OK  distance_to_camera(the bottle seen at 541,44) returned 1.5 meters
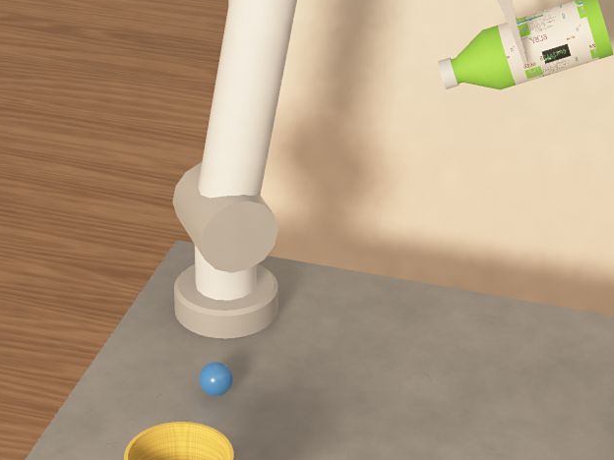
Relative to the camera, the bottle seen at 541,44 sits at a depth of 1.5 meters.
